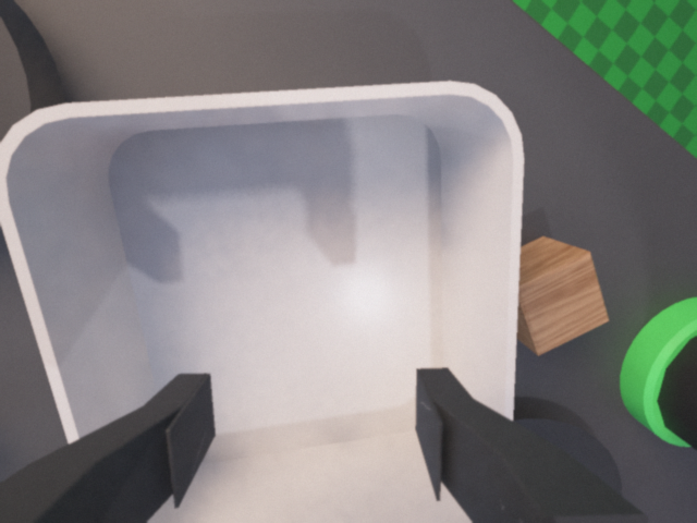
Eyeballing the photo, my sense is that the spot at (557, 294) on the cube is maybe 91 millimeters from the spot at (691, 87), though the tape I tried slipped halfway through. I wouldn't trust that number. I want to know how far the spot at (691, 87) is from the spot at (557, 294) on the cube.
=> It's about 1080 millimeters.
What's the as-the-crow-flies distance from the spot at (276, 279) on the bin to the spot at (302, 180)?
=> 49 millimeters
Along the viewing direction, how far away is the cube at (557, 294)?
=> About 179 millimeters.
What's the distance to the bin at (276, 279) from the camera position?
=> About 195 millimeters.
